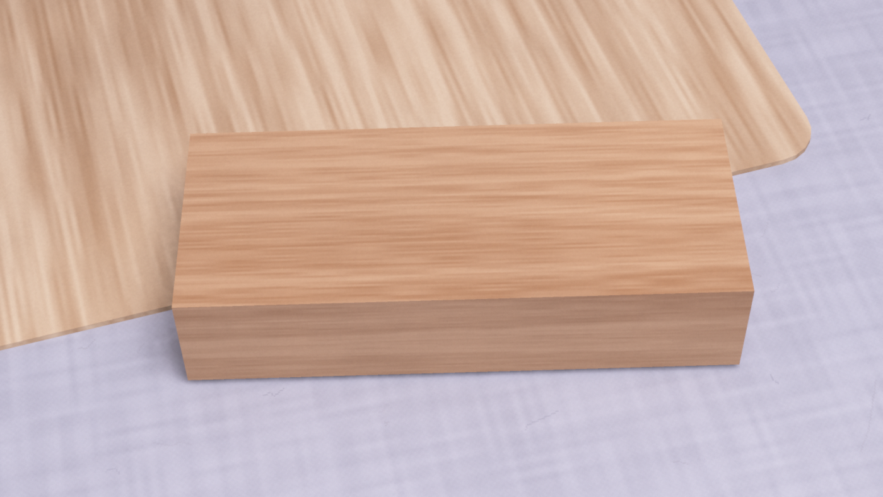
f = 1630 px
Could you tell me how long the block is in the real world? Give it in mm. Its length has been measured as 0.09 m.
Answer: 90mm
